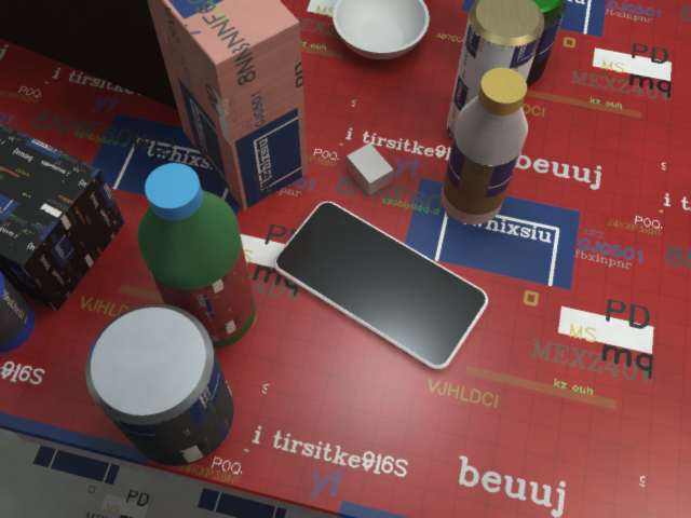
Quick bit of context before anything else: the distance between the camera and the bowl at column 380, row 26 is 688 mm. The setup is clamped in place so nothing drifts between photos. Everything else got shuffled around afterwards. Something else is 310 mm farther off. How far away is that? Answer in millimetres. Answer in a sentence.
That would be 998 mm.
